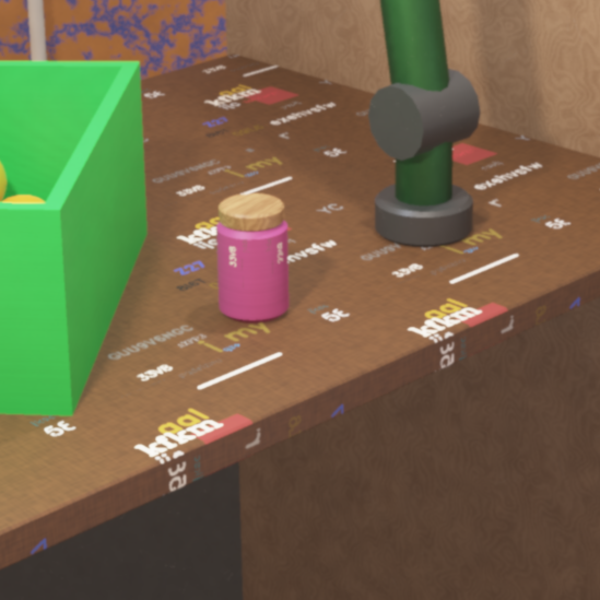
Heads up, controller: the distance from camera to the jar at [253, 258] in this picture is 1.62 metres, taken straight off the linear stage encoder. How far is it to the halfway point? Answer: Going by the figure you gave, it's 0.81 metres.
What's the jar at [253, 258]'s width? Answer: 0.06 metres
